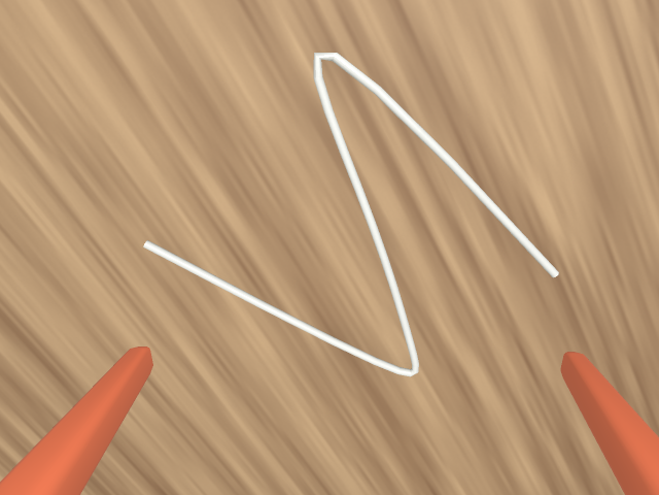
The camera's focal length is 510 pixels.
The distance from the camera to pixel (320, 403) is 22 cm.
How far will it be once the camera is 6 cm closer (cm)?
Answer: 16 cm
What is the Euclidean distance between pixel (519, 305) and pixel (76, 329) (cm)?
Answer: 17.8 cm
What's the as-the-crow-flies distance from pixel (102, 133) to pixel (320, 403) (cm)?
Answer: 13.6 cm
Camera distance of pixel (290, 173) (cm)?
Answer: 18.1 cm
